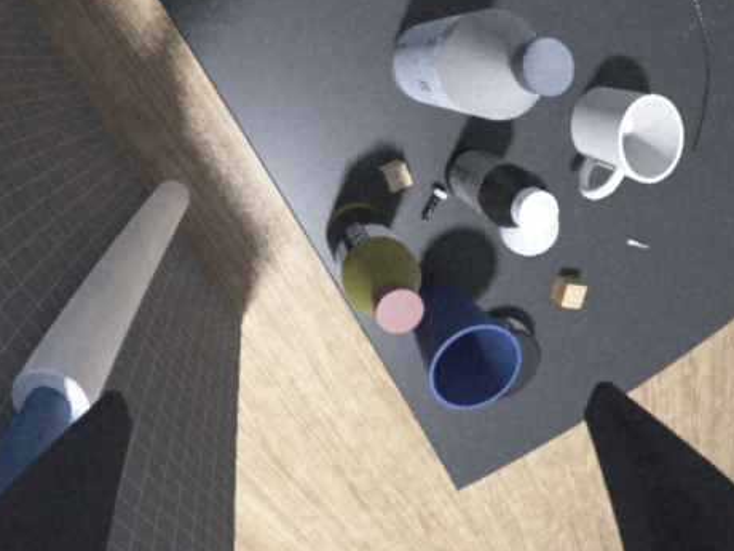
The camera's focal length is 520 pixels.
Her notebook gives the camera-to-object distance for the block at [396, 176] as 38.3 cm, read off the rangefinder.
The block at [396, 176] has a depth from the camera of 38.3 cm.
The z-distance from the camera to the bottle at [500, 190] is 32.2 cm.
